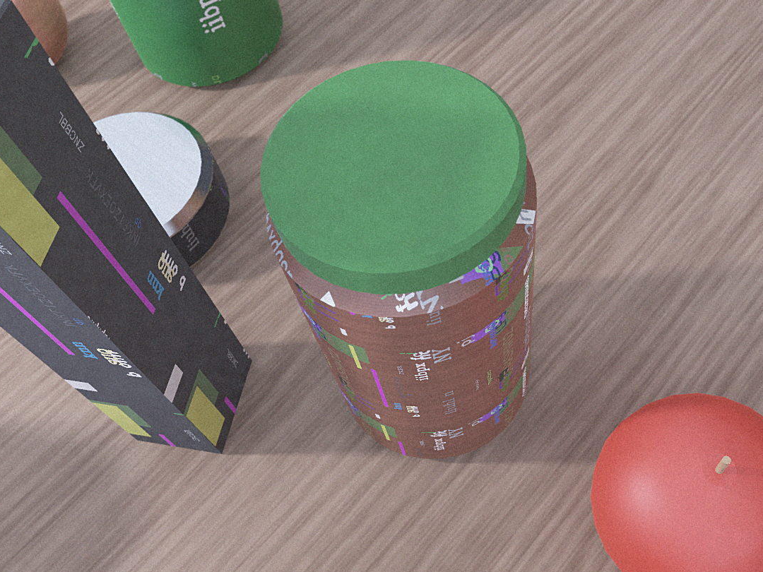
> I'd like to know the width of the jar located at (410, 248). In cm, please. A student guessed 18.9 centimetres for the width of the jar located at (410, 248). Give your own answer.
Just about 7.2 cm.
